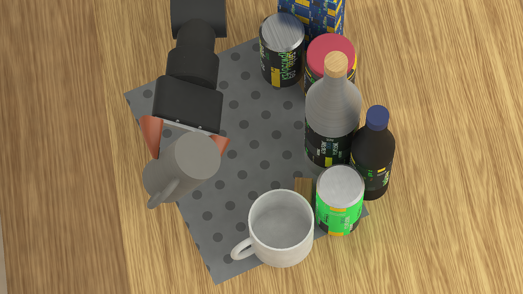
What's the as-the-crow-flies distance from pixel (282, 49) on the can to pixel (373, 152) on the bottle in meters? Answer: 0.22
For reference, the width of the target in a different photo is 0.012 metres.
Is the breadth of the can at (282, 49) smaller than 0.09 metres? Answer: Yes
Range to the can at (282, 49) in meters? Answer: 1.74
